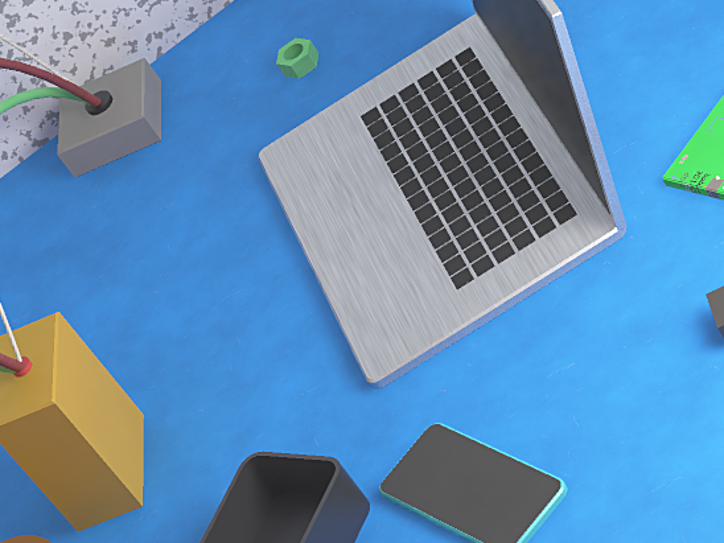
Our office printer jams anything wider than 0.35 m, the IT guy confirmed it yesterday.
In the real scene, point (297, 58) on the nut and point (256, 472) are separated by 0.5 m, point to point.
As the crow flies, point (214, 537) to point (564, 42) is 0.45 m.
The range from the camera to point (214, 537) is 2.15 m.
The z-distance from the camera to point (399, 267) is 2.3 m.
